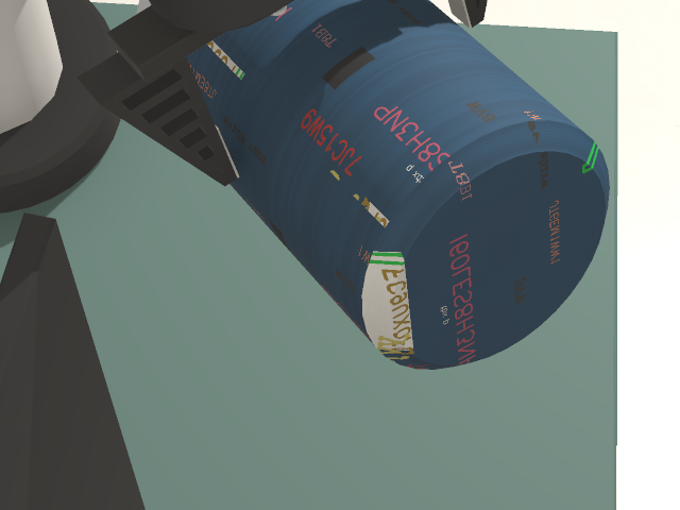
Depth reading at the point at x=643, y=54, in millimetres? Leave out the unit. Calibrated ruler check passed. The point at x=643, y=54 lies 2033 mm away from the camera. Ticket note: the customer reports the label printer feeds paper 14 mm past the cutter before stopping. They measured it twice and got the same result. 2033
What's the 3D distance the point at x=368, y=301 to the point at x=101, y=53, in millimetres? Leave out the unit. 489
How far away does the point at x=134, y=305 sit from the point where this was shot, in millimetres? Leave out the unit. 908
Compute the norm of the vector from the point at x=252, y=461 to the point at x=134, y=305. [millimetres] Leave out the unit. 103
